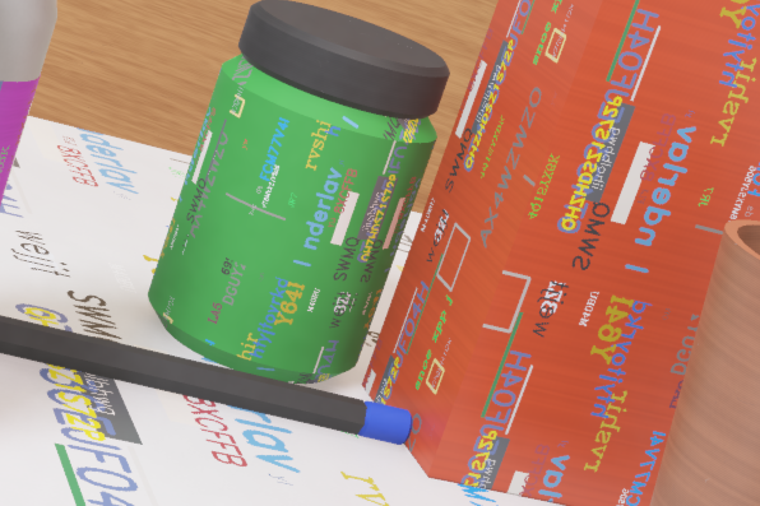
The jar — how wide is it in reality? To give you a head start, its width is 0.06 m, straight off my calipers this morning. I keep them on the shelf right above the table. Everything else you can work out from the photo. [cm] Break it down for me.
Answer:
Physical size ≈ 6.0 cm (given)
There's nothing to calculate: the width is 6.0 cm.
